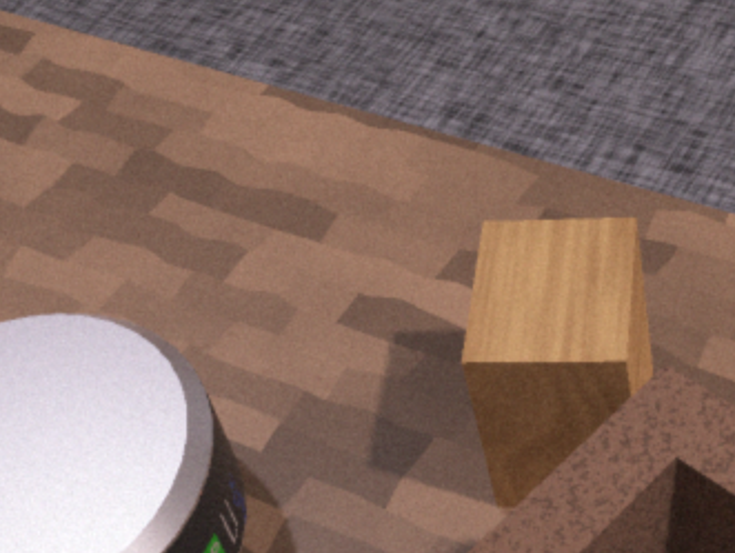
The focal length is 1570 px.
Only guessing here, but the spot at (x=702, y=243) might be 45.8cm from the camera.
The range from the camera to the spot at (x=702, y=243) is 36.7cm.
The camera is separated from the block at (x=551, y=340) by 29.3cm.
